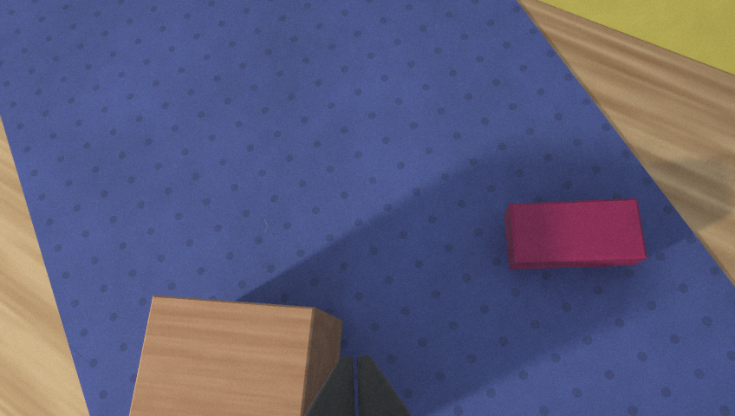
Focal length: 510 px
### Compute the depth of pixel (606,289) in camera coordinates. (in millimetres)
Approx. 192 mm.

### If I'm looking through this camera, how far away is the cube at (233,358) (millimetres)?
Approx. 150 mm.

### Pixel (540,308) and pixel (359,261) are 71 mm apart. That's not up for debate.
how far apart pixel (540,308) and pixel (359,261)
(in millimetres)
71 mm.

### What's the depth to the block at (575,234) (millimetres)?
Approx. 182 mm.

